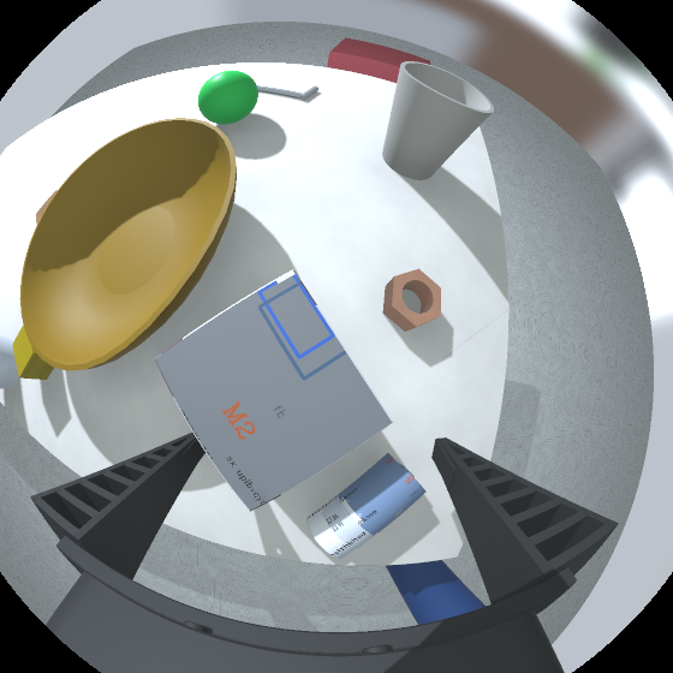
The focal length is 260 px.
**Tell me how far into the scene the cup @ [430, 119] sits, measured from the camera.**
~115 mm.

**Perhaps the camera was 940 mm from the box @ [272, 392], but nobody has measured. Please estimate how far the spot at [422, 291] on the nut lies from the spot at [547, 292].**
~1532 mm.

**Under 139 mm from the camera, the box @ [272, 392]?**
Yes.

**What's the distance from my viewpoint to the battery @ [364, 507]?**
~108 mm.

